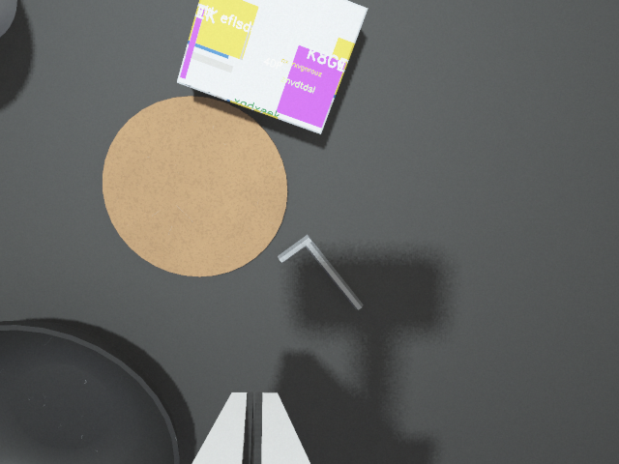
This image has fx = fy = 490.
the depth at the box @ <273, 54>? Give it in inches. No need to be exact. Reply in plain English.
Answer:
The box @ <273, 54> sits 8in from the camera.
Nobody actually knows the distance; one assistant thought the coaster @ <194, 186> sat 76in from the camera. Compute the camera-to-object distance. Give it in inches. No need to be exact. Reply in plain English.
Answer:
Measured from the camera, the coaster @ <194, 186> is 10in away.
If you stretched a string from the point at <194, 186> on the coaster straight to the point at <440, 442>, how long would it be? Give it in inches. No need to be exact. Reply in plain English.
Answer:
The direct distance between the point at <194, 186> on the coaster and the point at <440, 442> works out to 9in.
